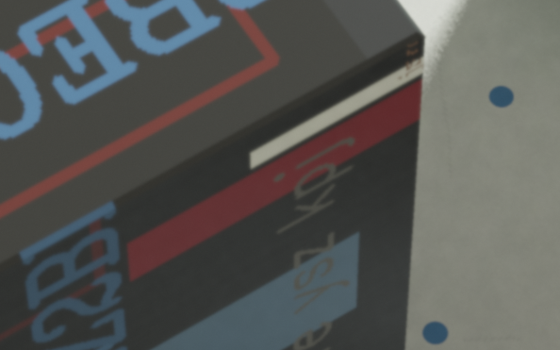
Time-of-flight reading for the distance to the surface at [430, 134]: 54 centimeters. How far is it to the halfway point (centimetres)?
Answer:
That would be 27 cm.
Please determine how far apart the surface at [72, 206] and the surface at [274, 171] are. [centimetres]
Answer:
It comes to 2.6 cm.
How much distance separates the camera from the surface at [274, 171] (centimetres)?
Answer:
40.6 cm from the camera.
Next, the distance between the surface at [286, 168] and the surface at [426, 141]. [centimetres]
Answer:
13.4 cm
